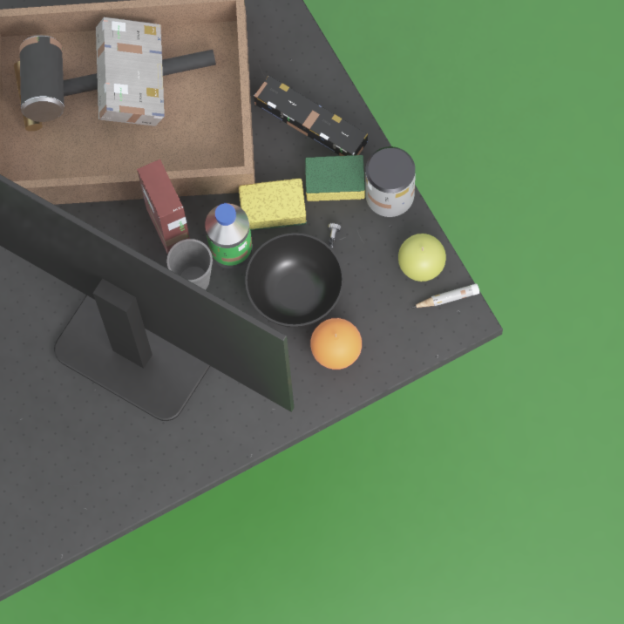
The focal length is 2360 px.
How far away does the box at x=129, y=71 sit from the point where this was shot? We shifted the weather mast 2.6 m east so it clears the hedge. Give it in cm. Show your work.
Actual size: about 10.0 cm
Edges: (98, 72), (161, 70)
Size in the image = sqrt((161 - 98)^2 + (72 - 70)^2) = 63 px
Distance = focal length * actual size / size in the image = 2360 * 10.0 / 63 = 374.6 cm
